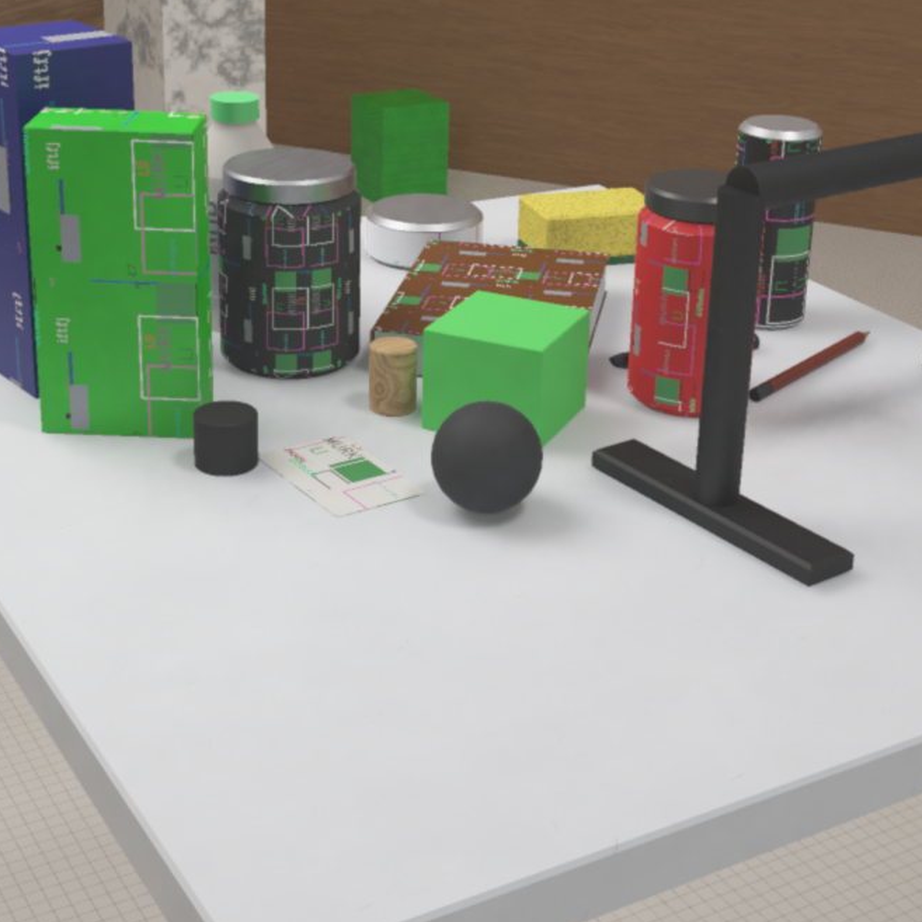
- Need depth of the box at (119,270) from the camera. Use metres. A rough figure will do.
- Maybe 0.94 meters.
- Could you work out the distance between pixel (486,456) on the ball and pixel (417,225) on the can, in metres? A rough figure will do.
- My estimate is 0.4 meters.
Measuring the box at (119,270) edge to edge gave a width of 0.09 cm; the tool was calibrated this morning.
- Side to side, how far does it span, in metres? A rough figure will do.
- Roughly 0.09 meters. The 0.09 cm figure must have the wrong number or unit.
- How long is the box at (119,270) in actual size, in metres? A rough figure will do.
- 0.18 meters.
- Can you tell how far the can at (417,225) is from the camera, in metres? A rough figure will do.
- 1.25 meters from the camera.
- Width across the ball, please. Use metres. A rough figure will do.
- Roughly 0.05 meters.
